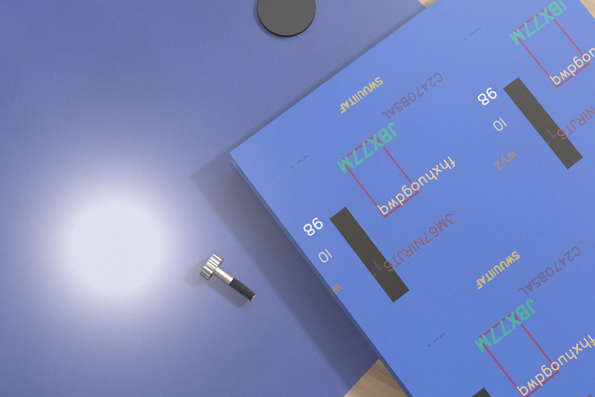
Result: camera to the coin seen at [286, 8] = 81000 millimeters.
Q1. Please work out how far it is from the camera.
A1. That 81000 millimeters doesn't fit this picture. I'd estimate 407 millimeters.

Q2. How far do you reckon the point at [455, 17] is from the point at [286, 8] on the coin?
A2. Approx. 61 millimeters.

